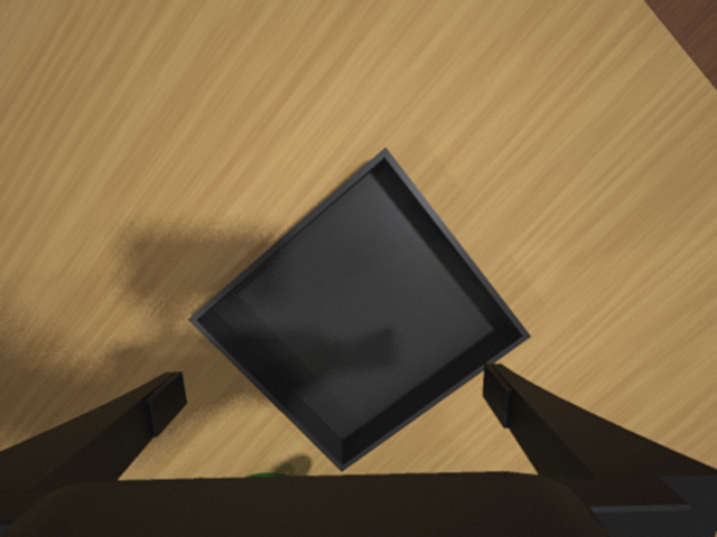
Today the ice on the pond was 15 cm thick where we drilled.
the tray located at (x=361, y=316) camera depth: 15.9 cm
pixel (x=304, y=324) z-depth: 16 cm
